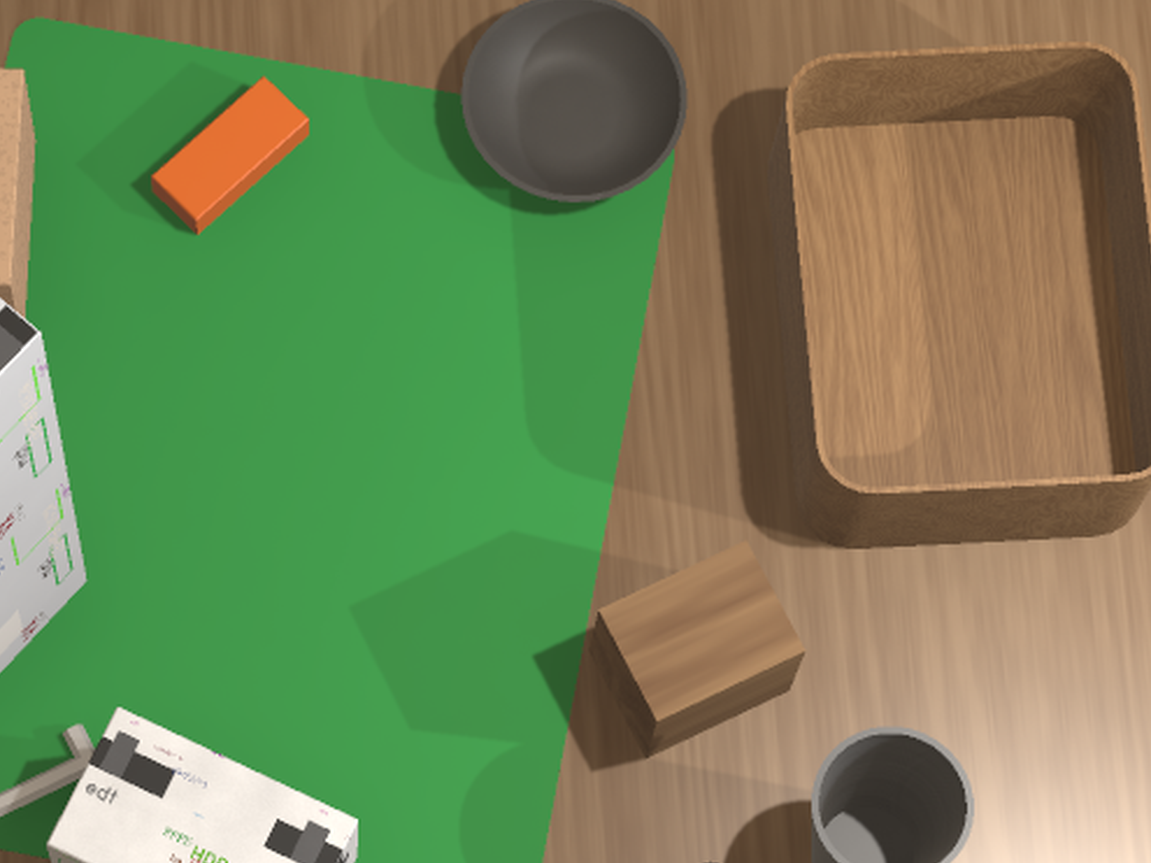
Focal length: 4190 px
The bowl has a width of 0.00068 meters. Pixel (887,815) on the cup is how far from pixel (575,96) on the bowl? Around 0.36 meters.
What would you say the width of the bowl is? It looks closer to 0.1 meters, so I'd double-check that 0.00068 meters.
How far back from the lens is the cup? It's roughly 1.83 meters from the lens.
